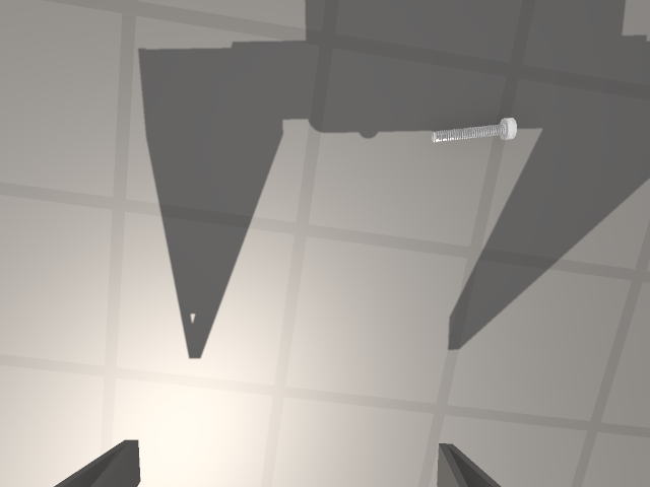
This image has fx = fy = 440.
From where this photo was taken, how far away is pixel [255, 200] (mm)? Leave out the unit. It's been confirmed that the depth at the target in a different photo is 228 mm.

123

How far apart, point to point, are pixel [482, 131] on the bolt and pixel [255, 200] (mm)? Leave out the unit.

65

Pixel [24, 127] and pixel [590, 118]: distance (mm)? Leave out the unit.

154

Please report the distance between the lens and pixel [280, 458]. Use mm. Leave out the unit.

139

